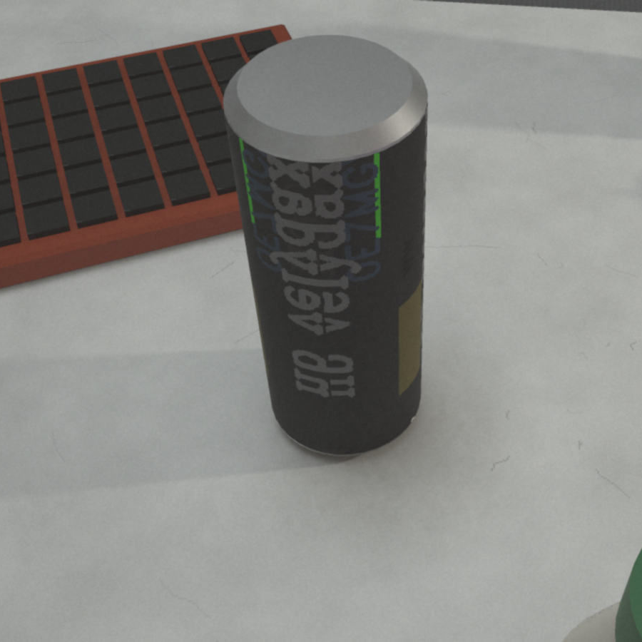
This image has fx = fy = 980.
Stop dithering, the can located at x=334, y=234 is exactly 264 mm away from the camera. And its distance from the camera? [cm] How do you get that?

Depth = 26.4 cm (given)
Answer: 26.4 cm
